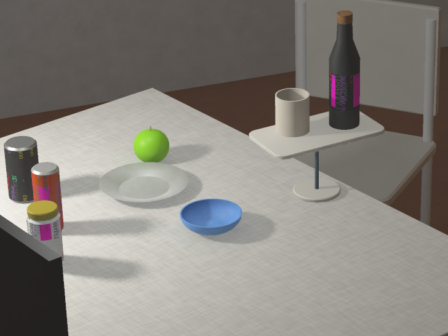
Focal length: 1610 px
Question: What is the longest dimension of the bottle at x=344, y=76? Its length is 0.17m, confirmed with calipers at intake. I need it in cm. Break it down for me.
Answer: Real span ≈ 17.0 cm (as stated)
So the length is 17.0 cm.
